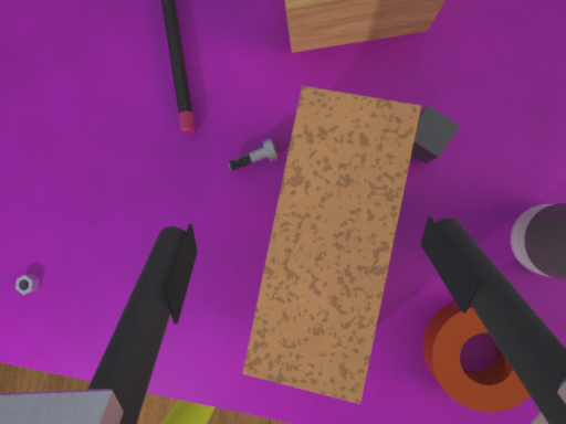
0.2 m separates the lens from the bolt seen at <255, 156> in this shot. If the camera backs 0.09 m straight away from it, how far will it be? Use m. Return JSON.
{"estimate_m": 0.29}
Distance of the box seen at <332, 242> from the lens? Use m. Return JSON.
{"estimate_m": 0.144}
